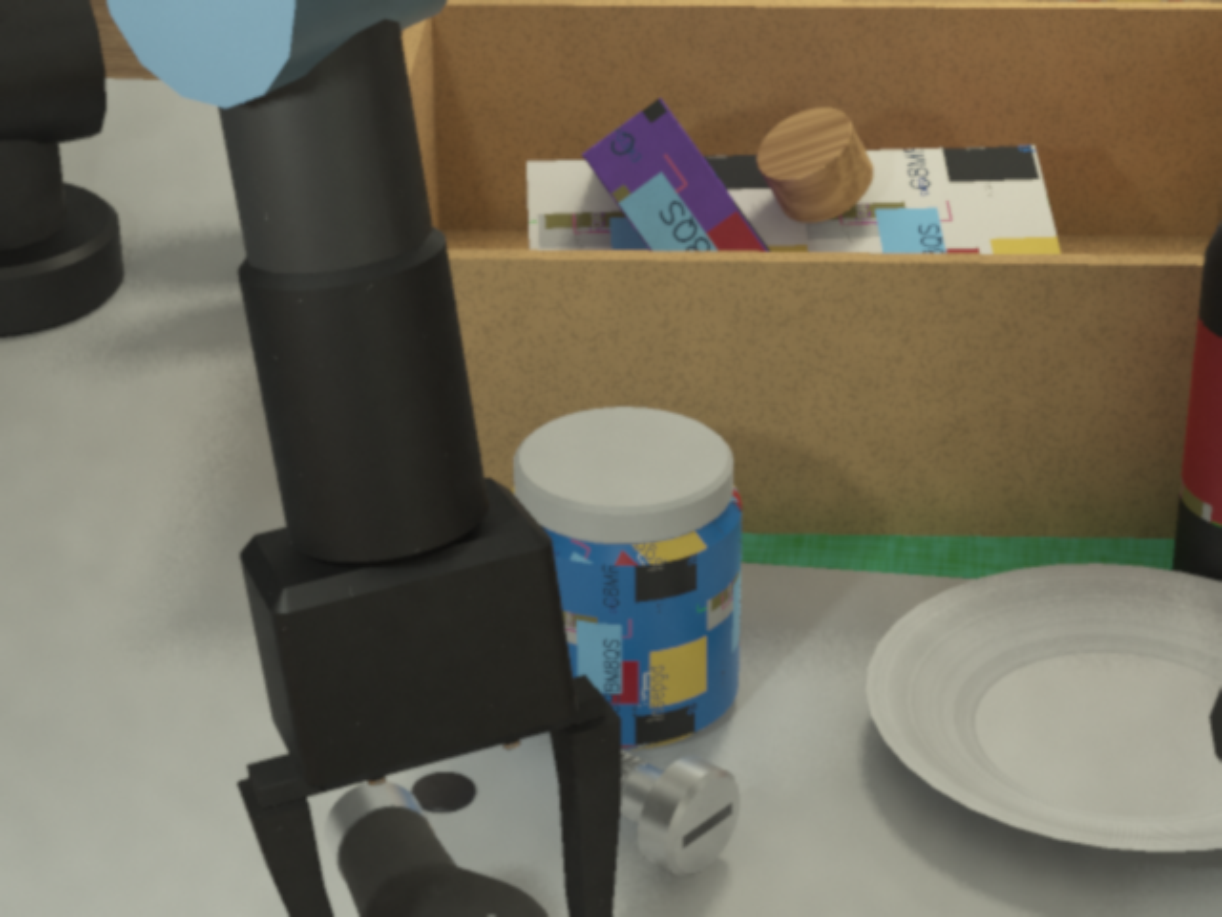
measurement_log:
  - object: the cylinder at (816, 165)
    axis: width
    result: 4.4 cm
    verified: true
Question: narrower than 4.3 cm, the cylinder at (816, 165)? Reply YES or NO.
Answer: NO

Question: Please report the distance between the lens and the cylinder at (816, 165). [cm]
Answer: 120.3 cm

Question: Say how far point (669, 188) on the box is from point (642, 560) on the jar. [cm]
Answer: 23.7 cm

